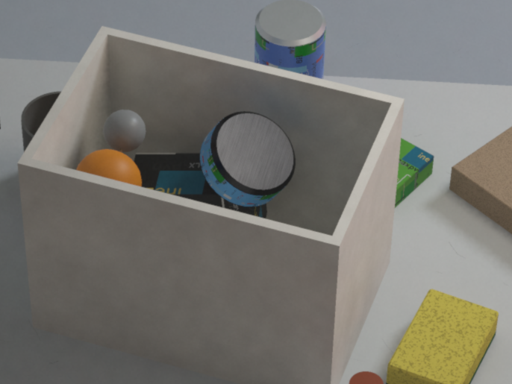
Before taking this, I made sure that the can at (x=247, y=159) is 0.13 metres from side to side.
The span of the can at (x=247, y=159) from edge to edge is 0.13 metres.
